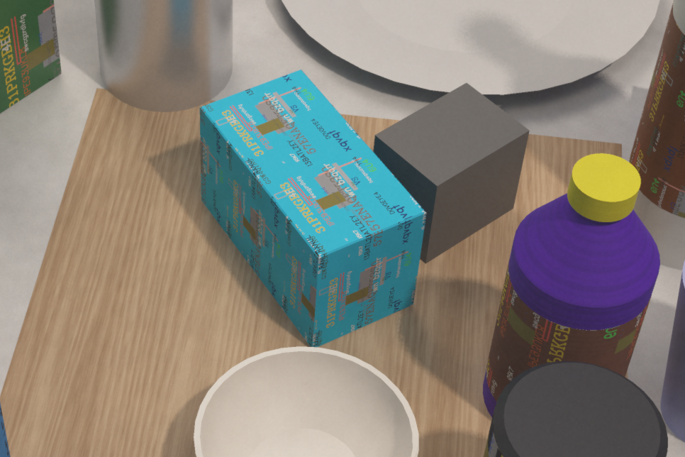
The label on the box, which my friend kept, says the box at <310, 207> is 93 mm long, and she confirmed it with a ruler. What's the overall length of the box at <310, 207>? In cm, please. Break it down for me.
Real size = 9.3 cm (your figure)
Answer: 9.3 cm
